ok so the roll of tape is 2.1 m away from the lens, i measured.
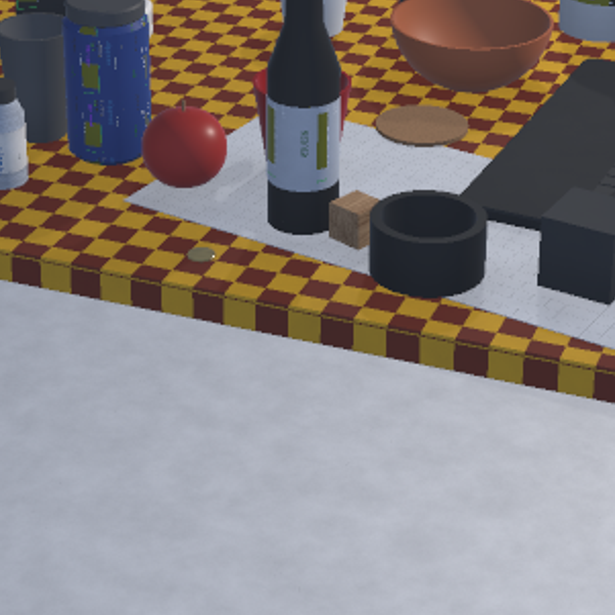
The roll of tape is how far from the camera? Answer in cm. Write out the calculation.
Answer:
Depth ≈ 210.0 cm, as given
No estimate is needed, so the answer is 210.0 cm.
